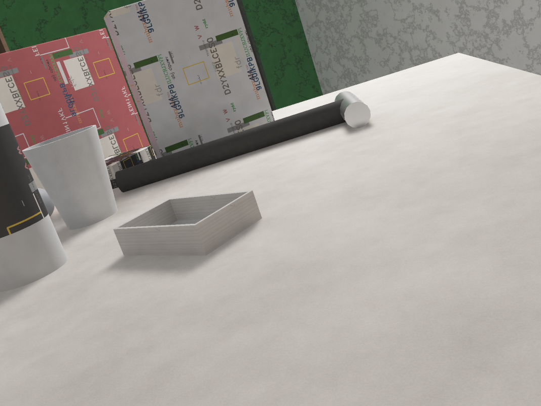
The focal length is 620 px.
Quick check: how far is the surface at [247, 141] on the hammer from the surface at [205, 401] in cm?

About 47.1 cm

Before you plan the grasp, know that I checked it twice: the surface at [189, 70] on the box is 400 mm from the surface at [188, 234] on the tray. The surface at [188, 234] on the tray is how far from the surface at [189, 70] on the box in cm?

40 cm

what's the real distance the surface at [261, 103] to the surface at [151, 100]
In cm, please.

About 13.9 cm

